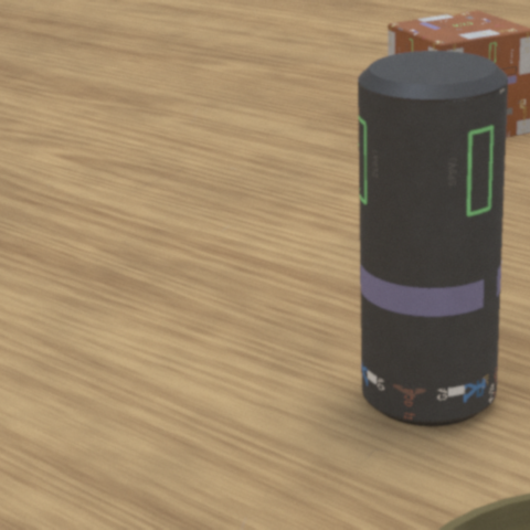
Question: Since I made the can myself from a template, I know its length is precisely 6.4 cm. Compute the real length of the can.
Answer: 6.4 cm

